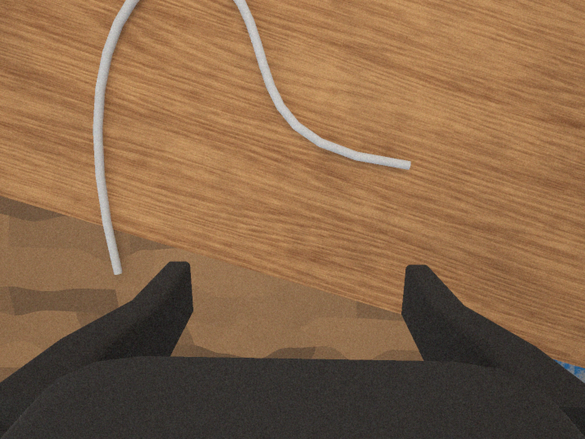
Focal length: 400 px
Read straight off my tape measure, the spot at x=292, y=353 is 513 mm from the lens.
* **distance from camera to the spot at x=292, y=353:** 513 mm.
